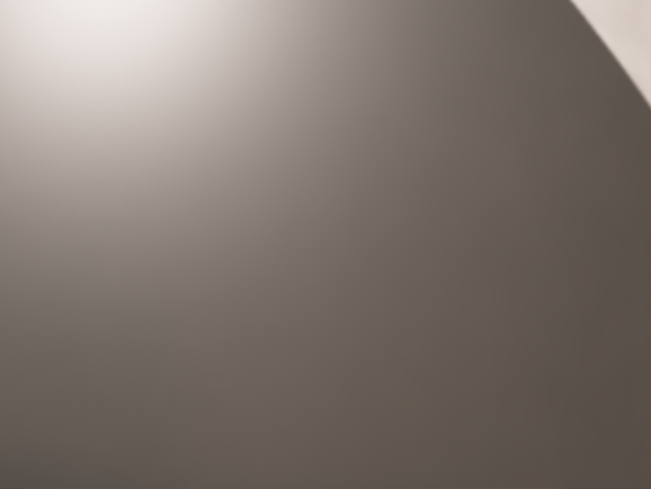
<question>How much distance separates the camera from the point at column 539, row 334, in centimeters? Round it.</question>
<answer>roughly 27 centimeters</answer>
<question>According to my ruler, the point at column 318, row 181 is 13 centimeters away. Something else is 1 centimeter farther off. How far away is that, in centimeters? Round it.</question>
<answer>14 centimeters</answer>
